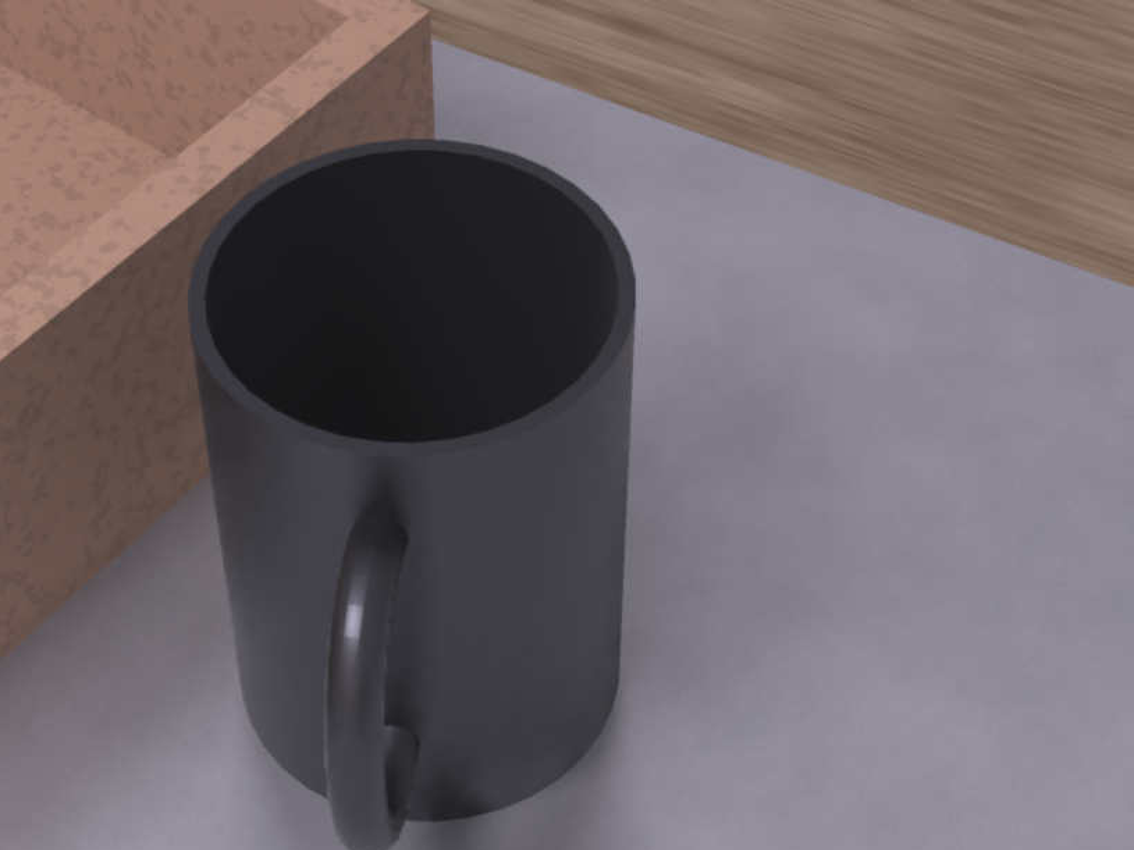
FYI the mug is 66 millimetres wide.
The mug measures 66 millimetres across.
